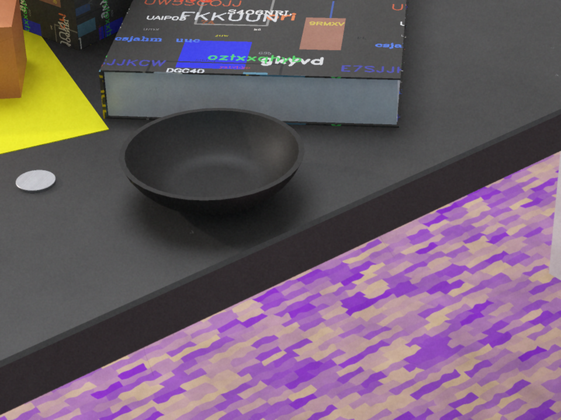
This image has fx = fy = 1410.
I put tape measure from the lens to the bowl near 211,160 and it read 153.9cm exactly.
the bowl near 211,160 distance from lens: 153.9cm
